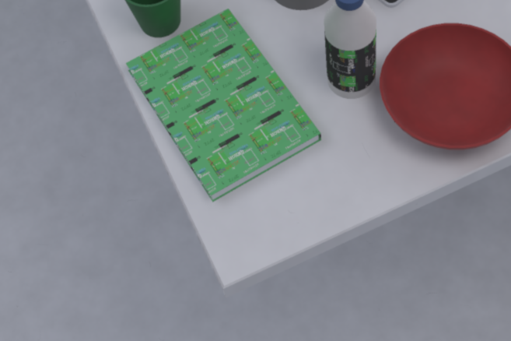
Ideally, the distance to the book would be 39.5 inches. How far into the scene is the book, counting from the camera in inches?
Around 49.5 inches.
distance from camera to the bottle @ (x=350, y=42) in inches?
Around 45.8 inches.
